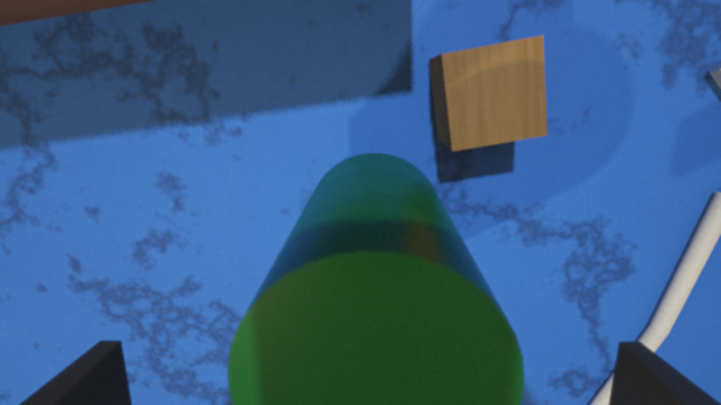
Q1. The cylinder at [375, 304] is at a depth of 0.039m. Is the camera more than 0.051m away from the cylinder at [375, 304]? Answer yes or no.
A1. no

